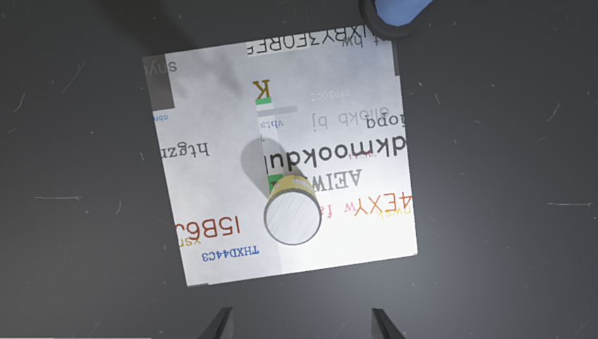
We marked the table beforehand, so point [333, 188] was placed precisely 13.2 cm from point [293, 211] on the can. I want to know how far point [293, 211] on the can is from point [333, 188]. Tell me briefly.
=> According to the information above, 13.2 cm.
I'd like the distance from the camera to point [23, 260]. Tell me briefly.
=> Depth: 41.7 cm.
